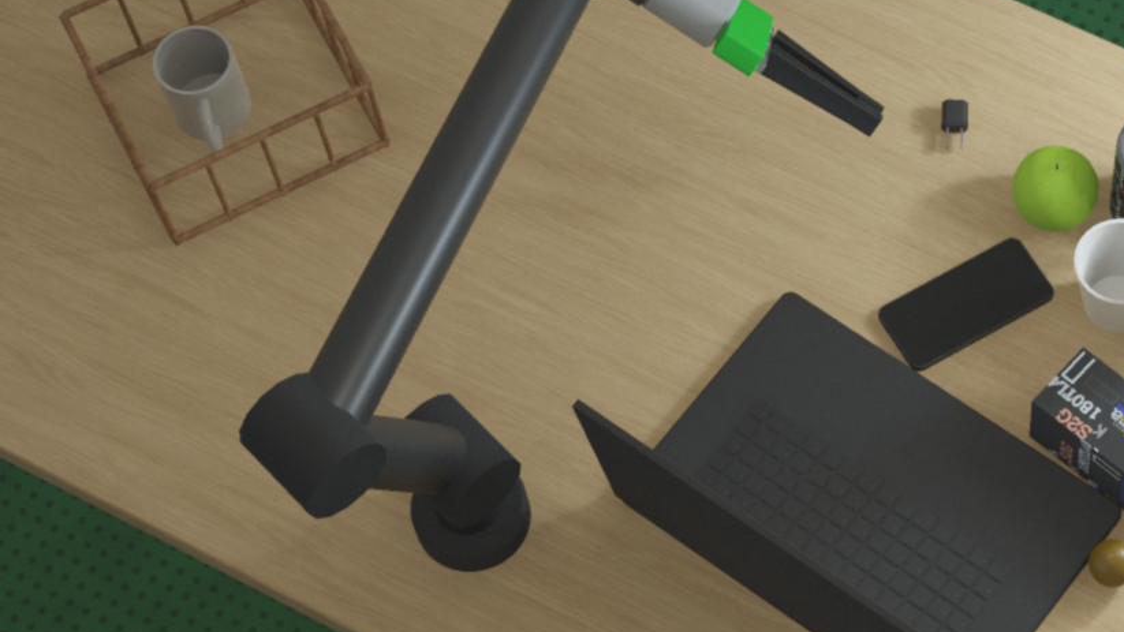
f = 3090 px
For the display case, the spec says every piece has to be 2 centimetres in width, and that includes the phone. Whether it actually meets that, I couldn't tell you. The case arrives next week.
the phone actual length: 14 centimetres
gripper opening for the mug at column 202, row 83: 7 centimetres
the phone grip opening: 7 centimetres
